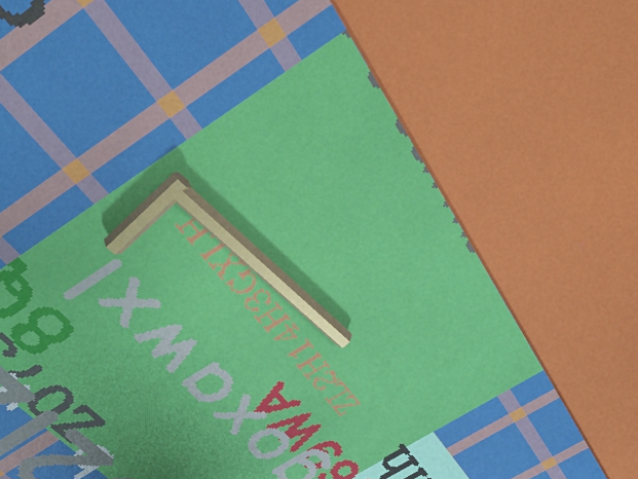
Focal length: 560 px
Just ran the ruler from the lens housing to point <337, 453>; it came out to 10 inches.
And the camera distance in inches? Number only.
10
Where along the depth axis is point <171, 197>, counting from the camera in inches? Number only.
7.4
